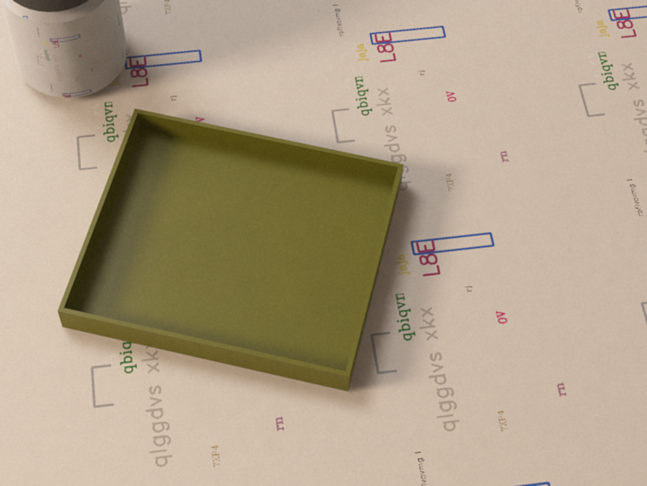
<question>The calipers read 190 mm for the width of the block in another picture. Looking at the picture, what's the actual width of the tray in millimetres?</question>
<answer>roughly 179 mm</answer>
